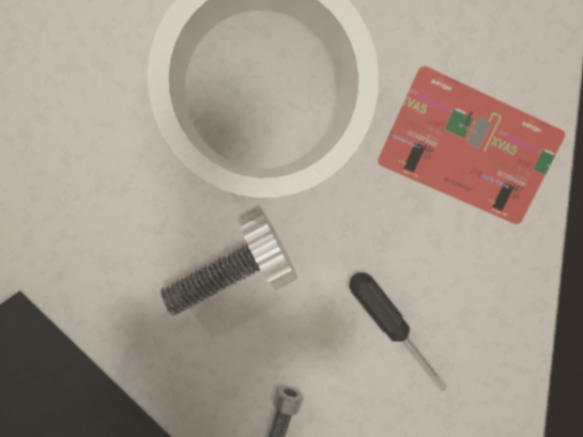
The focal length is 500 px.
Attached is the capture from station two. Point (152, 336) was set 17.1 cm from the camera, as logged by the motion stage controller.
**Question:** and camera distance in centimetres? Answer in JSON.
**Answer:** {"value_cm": 17.1}

